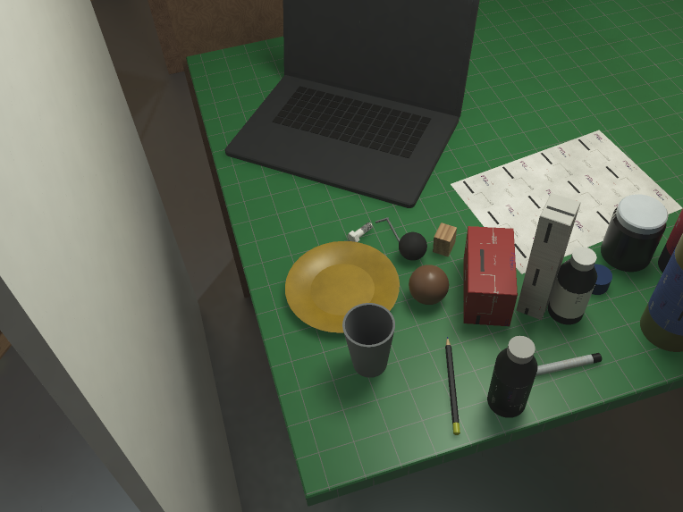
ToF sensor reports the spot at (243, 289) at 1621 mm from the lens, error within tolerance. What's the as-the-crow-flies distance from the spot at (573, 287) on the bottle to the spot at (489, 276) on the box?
The straight-line distance between the spot at (573, 287) on the bottle and the spot at (489, 276) on the box is 86 mm.
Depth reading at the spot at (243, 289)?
The distance between the lens and the spot at (243, 289) is 1621 mm.
